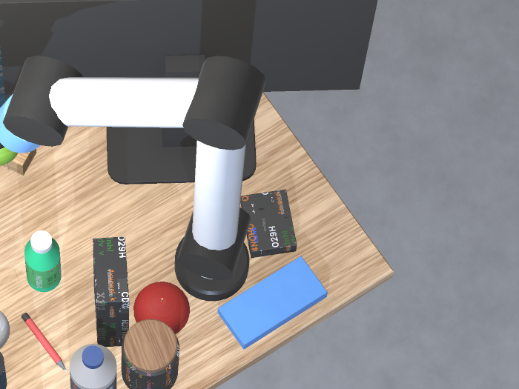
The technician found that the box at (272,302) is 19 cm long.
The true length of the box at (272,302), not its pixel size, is 19 cm.
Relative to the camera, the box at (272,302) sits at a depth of 503 cm.
